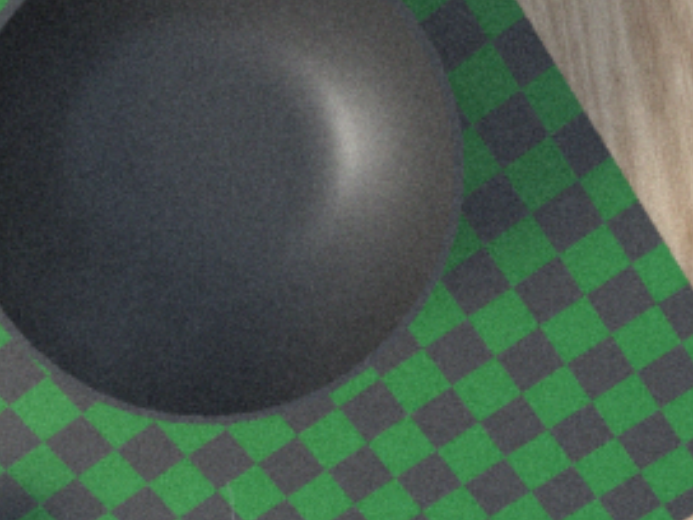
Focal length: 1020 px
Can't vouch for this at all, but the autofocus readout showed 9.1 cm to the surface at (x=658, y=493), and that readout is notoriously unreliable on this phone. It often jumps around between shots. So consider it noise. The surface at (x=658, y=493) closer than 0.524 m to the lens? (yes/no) yes
